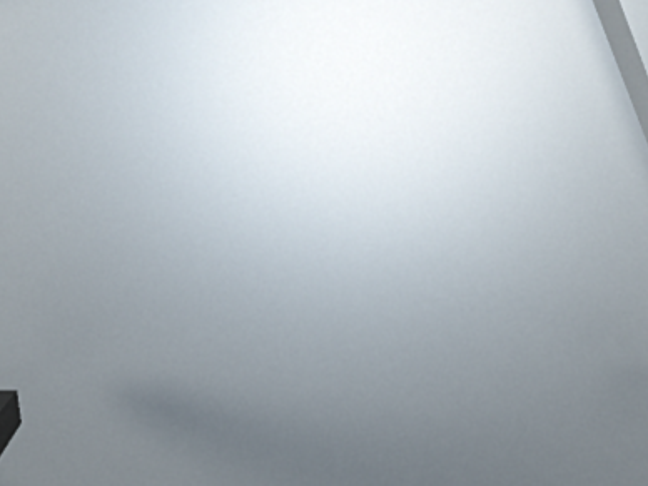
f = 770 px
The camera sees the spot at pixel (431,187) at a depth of 130 mm.
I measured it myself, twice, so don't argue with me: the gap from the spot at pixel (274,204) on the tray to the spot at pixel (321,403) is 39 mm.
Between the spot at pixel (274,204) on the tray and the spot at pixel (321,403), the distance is 39 mm.
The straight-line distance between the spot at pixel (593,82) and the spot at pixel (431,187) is 32 mm.
